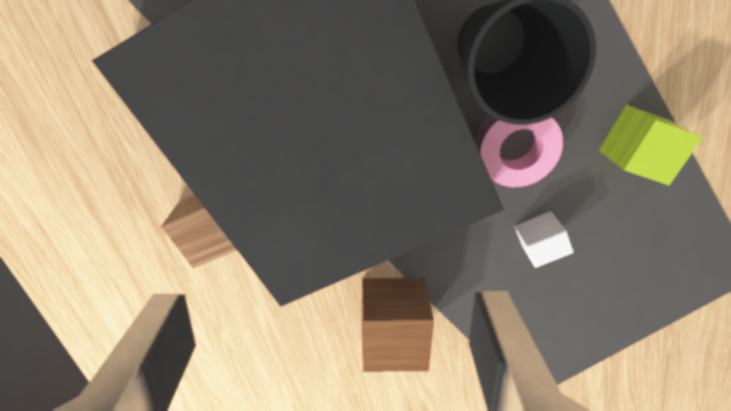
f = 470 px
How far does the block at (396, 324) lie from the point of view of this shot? About 367 mm from the camera.
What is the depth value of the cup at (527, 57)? I'd estimate 314 mm.
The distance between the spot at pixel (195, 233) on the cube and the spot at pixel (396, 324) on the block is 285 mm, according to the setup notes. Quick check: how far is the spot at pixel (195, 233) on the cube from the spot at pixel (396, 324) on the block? 285 mm, as you mentioned.
